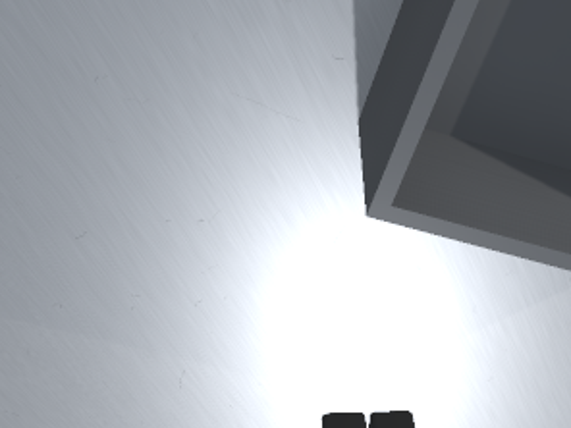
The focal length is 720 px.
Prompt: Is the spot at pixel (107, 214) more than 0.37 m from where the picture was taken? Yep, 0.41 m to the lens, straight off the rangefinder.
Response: Yes.

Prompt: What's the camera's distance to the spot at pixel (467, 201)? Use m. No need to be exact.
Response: 0.31 m.

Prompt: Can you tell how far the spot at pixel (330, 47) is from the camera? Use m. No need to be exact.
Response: 0.35 m.

